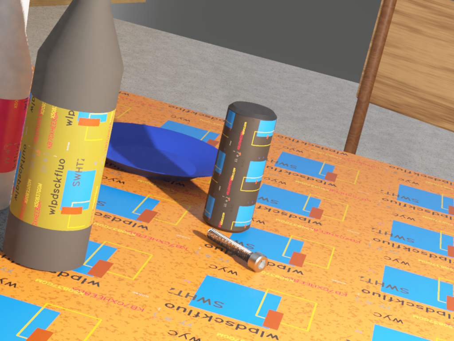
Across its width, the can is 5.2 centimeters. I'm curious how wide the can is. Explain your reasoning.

True size: about 5.2 cm, as given
Answer: 5.2 cm
